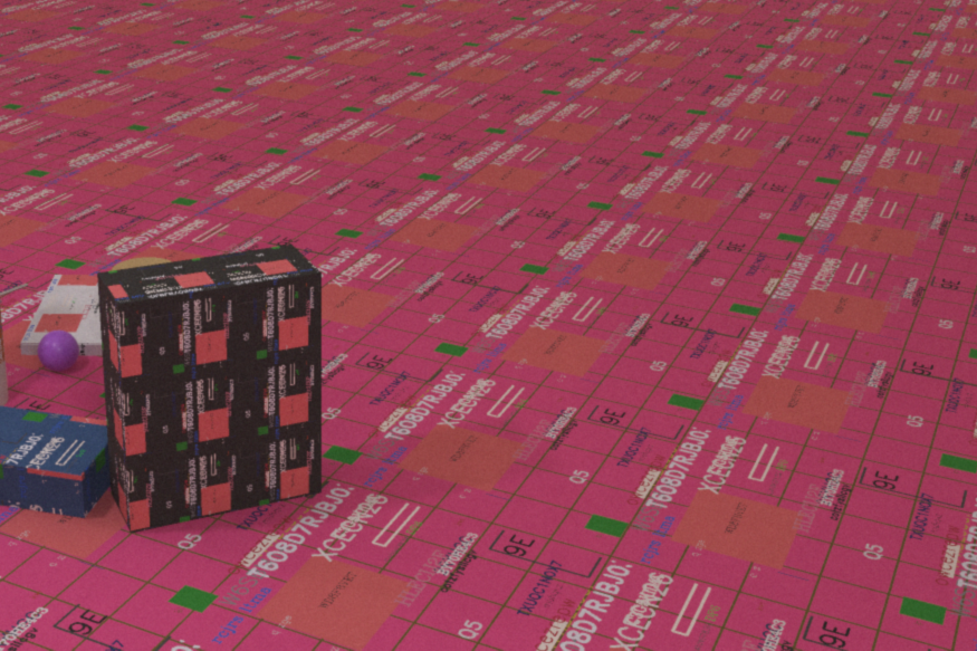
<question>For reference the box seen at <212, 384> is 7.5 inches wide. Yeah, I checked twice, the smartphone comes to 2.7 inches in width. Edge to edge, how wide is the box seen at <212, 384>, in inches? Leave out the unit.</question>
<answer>7.5</answer>
